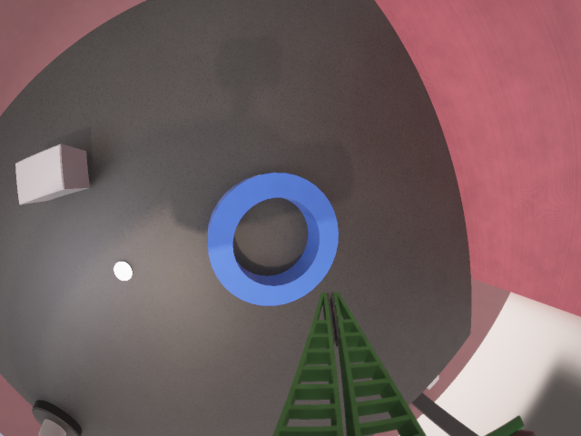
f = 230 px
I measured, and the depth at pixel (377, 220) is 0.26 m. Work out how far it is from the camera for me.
0.26 m

